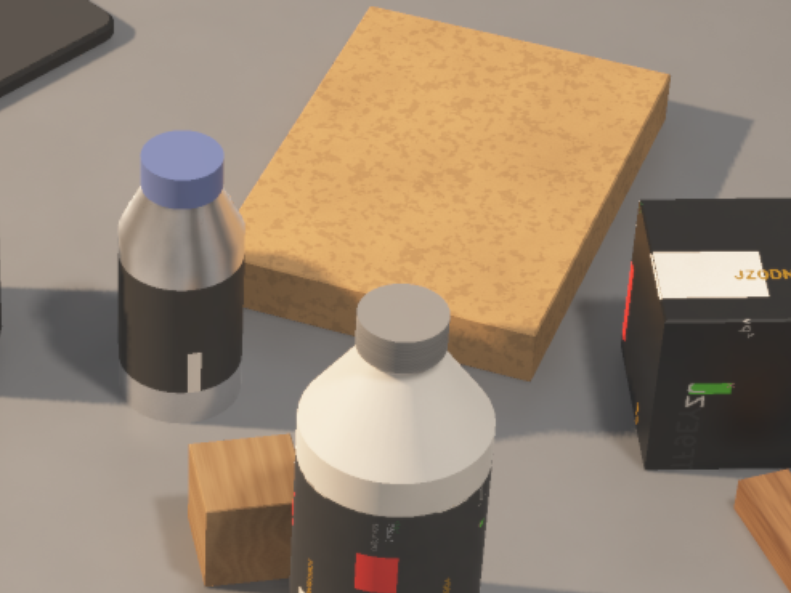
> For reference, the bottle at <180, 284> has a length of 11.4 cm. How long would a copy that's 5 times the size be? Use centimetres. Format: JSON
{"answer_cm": 57}
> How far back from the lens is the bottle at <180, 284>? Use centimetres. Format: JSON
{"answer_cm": 123.2}
